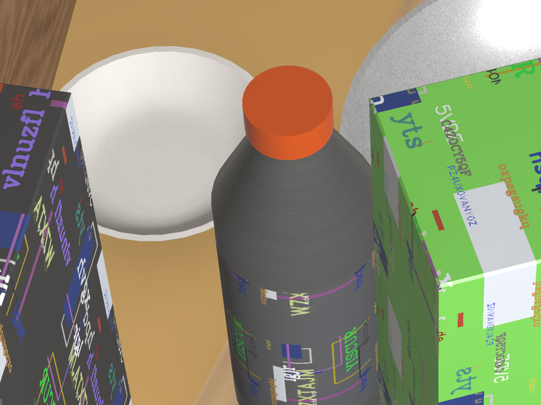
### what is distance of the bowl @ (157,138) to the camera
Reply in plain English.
That's 101.2 cm.

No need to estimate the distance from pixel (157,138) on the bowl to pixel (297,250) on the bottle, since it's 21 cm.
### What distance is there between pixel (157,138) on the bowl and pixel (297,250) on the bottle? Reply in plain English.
It's 21 cm, as stated.

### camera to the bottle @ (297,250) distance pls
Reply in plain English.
The camera is 83.7 cm from the bottle @ (297,250).

